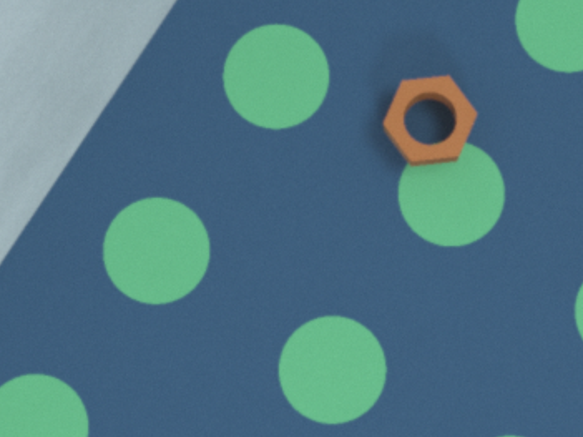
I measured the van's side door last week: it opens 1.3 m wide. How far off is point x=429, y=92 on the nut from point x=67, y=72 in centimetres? 5.9 centimetres
